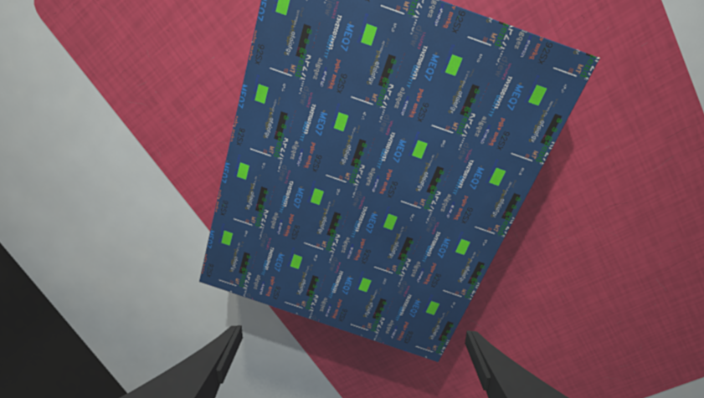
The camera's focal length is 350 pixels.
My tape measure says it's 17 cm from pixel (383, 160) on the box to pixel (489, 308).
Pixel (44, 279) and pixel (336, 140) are 31 cm apart.
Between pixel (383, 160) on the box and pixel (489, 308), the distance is 17 cm.
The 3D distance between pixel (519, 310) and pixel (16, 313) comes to 55 cm.
